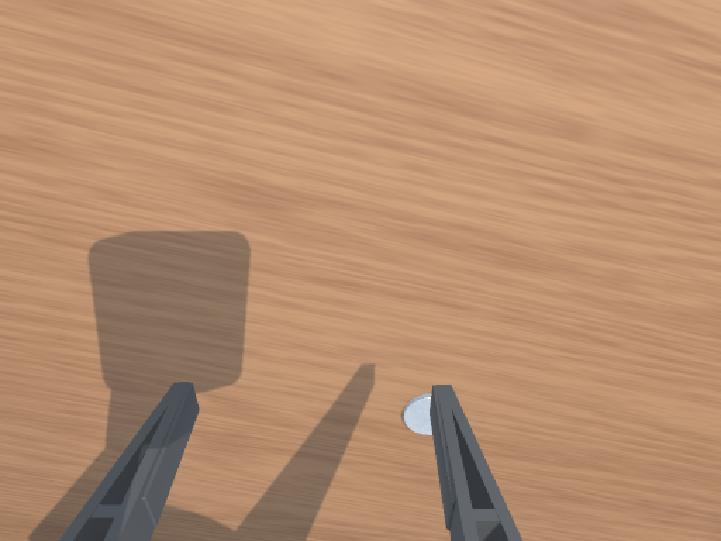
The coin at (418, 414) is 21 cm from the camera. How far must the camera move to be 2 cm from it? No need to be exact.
19 cm

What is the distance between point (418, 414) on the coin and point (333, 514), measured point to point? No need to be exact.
approximately 9 cm

